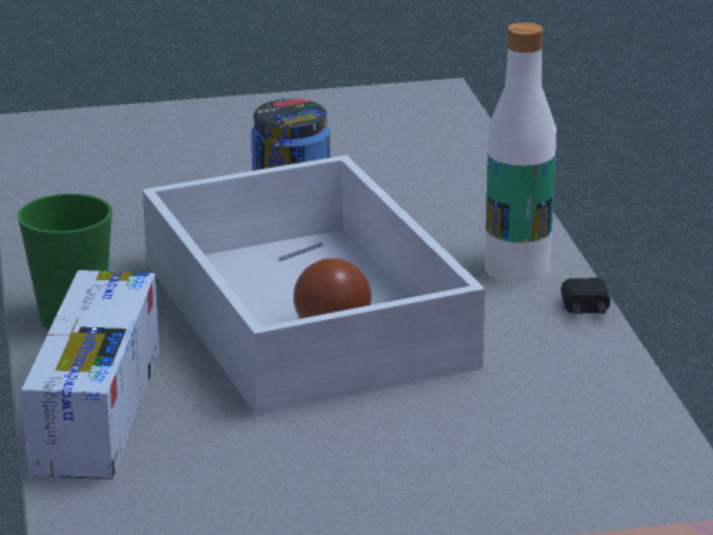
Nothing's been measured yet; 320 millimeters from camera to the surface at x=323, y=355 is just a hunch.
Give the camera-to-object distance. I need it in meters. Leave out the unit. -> 1.67
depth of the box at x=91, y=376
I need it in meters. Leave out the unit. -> 1.57
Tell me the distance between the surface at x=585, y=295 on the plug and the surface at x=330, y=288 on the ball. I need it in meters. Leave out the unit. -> 0.23
